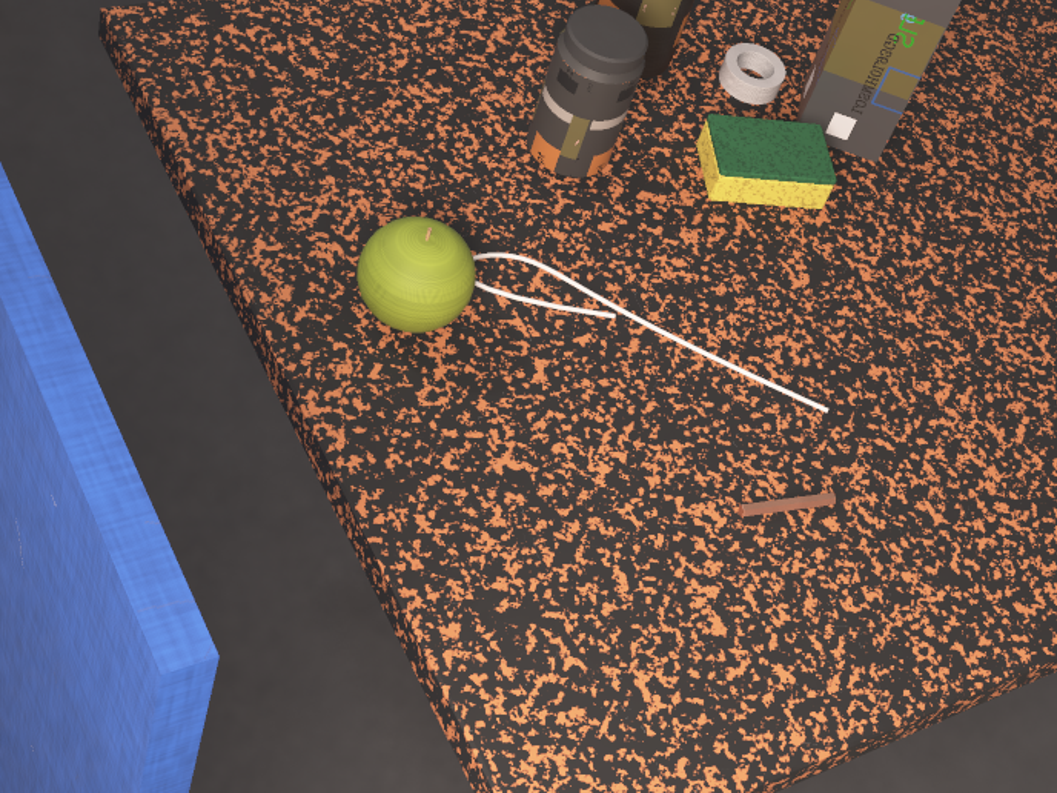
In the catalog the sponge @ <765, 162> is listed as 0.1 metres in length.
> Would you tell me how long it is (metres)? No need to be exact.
0.1 metres
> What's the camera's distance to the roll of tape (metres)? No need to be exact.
1.5 metres
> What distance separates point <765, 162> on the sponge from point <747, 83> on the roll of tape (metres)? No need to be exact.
0.1 metres
